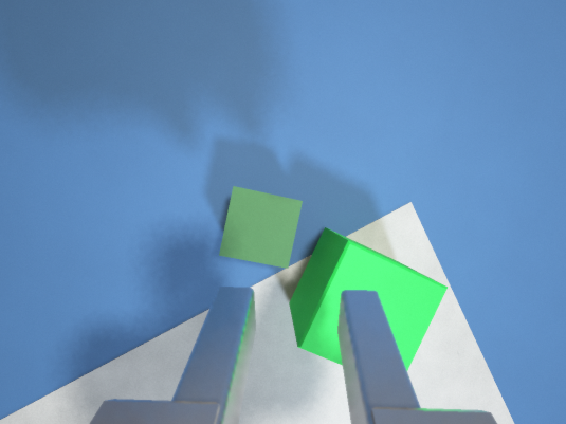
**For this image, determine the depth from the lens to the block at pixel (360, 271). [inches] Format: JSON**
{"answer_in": 4.6}

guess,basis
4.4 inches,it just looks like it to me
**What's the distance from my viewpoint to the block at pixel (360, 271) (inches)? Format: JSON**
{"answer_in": 4.6}

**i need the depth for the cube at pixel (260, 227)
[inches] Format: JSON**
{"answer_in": 5.2}

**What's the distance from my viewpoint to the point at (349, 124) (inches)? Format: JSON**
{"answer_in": 6.5}

